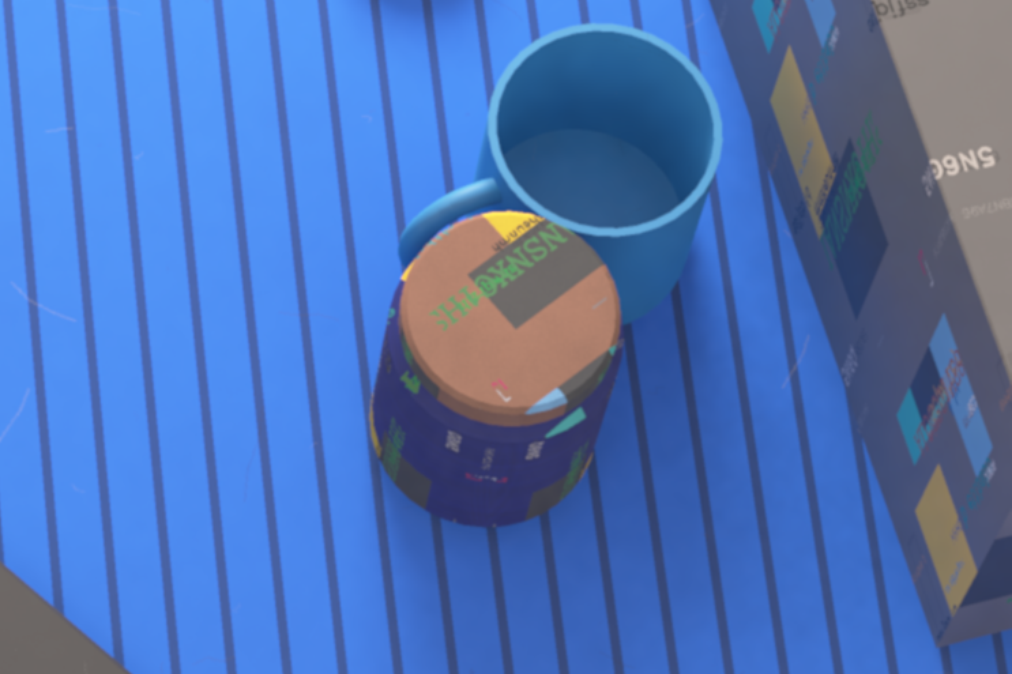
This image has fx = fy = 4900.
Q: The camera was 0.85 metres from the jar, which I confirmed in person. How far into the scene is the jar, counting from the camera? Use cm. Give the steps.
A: Depth = 85.0 cm (from the question)
So the depth is 85.0 cm.
